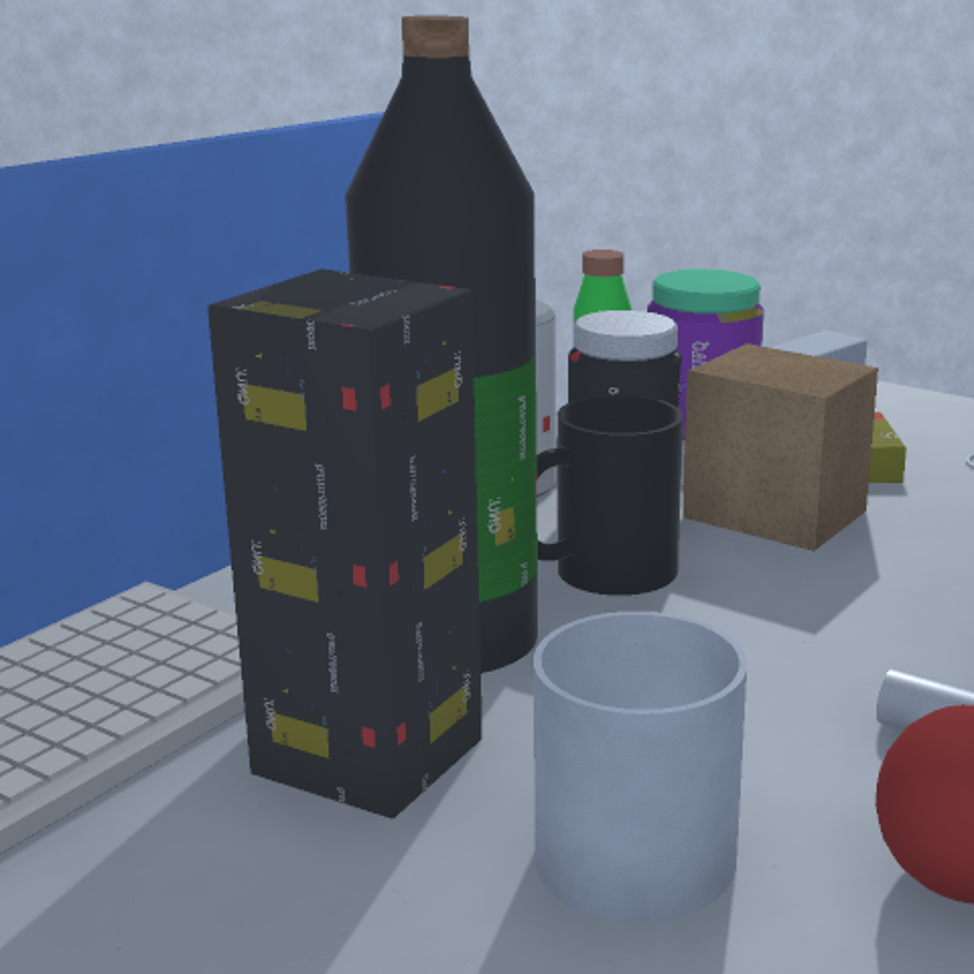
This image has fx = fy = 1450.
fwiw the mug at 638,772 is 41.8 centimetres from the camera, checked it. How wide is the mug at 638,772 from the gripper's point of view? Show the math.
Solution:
Distance from the camera ≈ 41.8 cm (given)
Edge pixels: (534, 766), (741, 766)
Size in pixels = 741 - 534 = 207 px
Actual size = distance from the camera * size in pixels / focal length = 41.8 * 207 / 1450 = 6.0 cm
